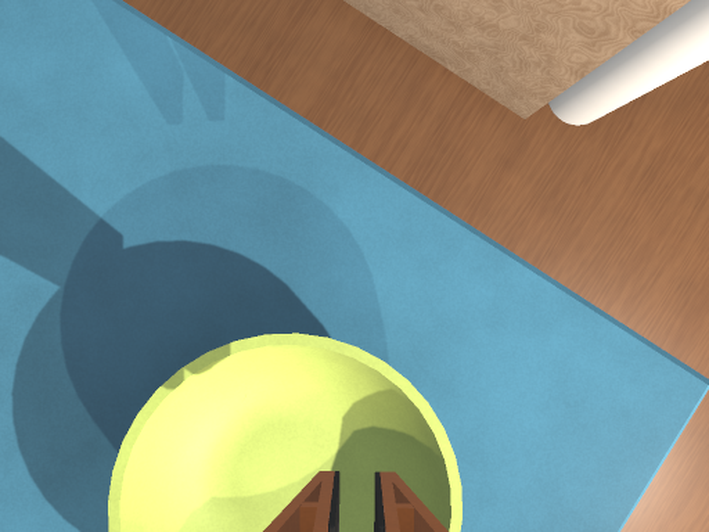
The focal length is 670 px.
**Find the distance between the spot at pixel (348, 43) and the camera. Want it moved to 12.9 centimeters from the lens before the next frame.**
Roughly 96.3 centimeters

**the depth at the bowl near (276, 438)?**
Roughly 20 centimeters

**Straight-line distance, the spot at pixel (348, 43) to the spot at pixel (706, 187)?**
Roughly 56.6 centimeters

